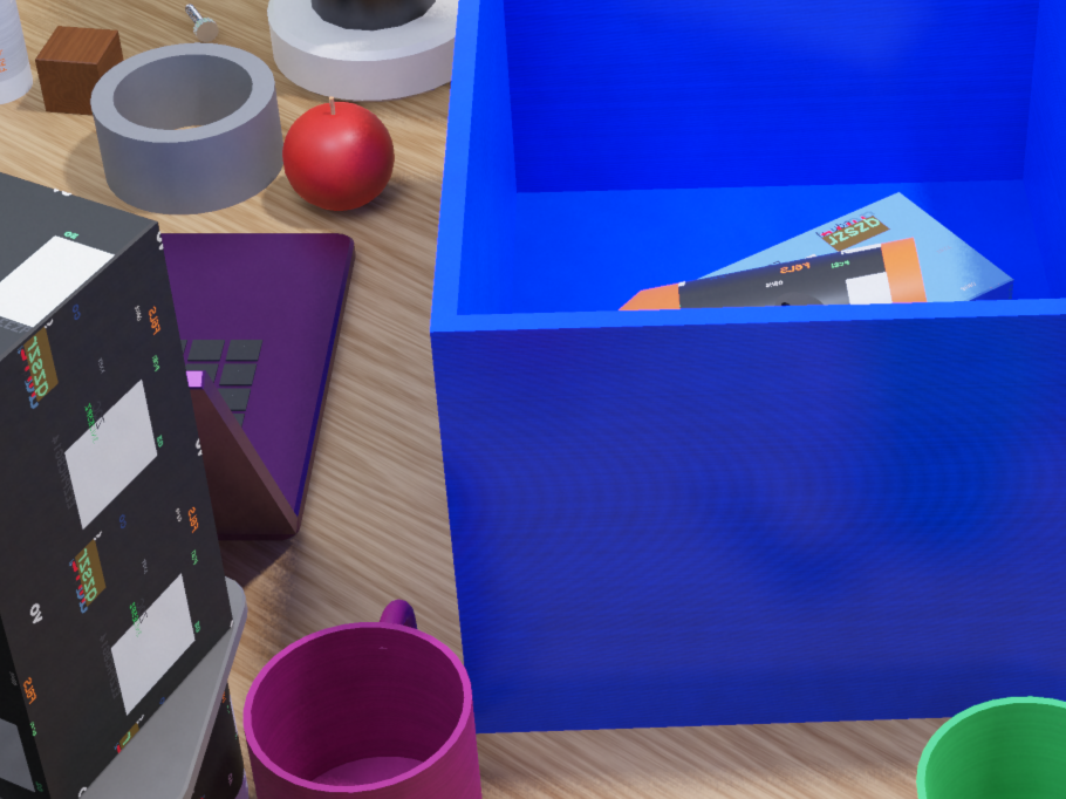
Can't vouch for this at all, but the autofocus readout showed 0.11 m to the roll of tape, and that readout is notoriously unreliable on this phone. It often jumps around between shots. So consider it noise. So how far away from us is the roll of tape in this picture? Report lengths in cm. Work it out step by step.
True span: about 9.7 cm
Opposite edges: (98, 144), (277, 114)
Span in pixels = sqrt((277 - 98)^2 + (144 - 114)^2) = 181 px
Focal length: about 2380 px
Distance = focal length * true span / span in pixels = 2380 * 9.7 / 181 = 127.5 cm
